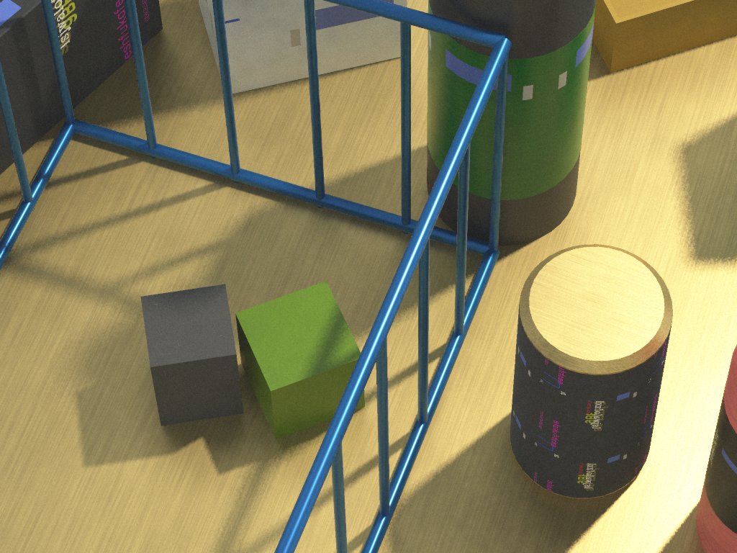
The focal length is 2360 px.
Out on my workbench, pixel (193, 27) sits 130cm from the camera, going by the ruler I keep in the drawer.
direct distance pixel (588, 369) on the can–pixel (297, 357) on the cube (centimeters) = 16.1
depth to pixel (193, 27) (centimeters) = 130
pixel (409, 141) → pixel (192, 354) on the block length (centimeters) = 15.1
